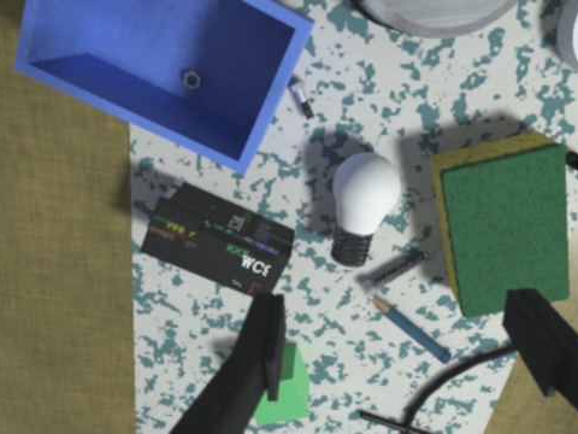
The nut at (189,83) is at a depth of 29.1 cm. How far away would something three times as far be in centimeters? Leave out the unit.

87.3

